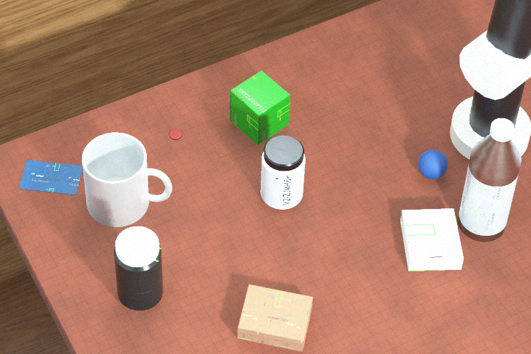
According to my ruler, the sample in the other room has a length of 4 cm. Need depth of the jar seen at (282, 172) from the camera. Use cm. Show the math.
True size ≈ 11.1 cm
Opposite edges: (281, 209), (284, 135)
Apparent size = √((284 − 281)² + (209 − 135)²) = 74 px
Focal length ≈ 1490 px
Depth = focal length × true size / apparent size = 1490 × 11.1 / 74 = 223.5 cm
